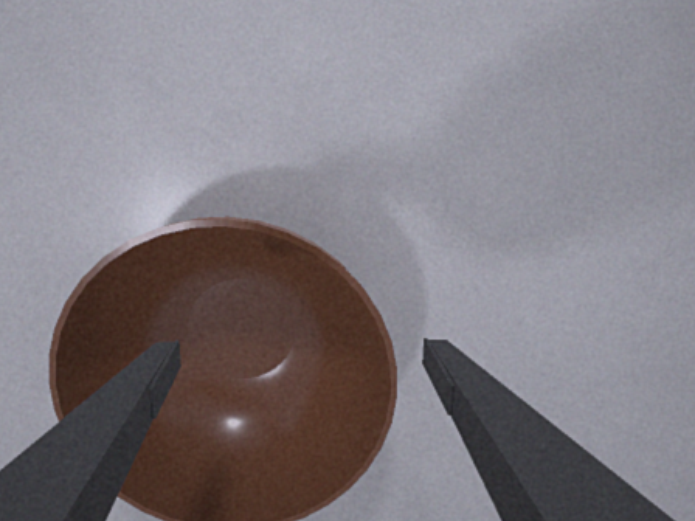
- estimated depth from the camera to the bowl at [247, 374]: 27.7 centimetres
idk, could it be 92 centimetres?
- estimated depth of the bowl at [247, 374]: 27.7 centimetres
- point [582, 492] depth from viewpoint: 9.9 centimetres
